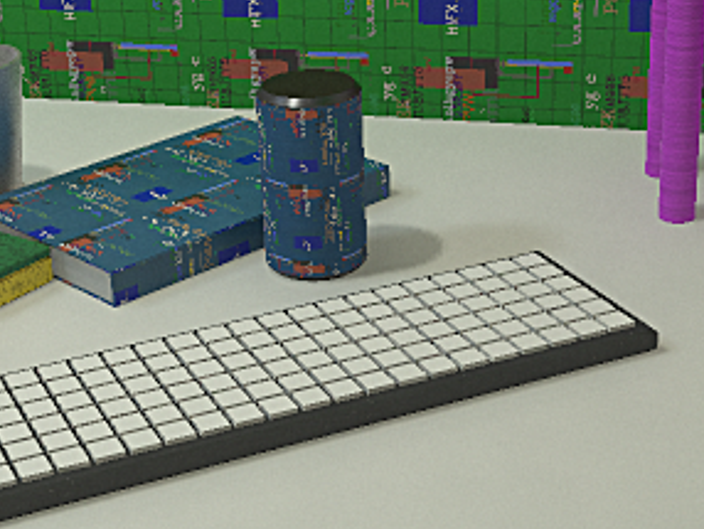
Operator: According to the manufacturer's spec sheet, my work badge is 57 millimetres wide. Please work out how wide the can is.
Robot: Approximately 63 millimetres.
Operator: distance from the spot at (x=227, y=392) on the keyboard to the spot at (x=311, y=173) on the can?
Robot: Approximately 186 millimetres.
